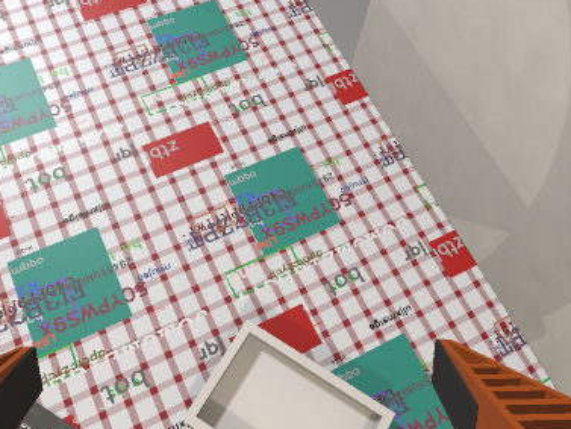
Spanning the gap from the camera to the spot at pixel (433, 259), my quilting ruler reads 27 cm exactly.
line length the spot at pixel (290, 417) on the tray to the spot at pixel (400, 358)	6 cm
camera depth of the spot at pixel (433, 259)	27 cm
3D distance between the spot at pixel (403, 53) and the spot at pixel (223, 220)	51 cm
